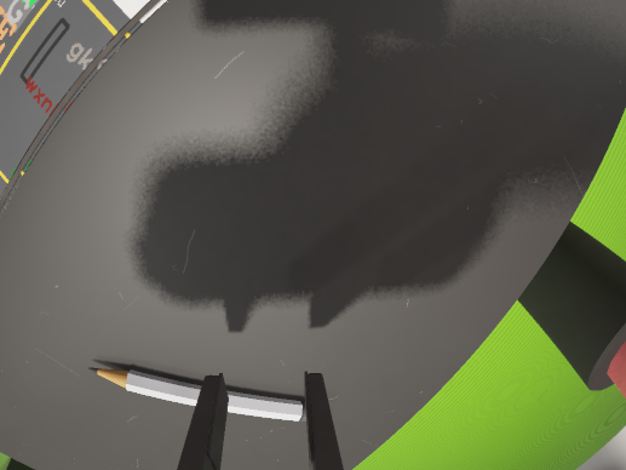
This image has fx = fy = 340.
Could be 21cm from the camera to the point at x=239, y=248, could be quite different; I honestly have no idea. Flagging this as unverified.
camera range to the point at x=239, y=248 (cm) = 11.5
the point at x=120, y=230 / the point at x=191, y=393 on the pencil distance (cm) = 8
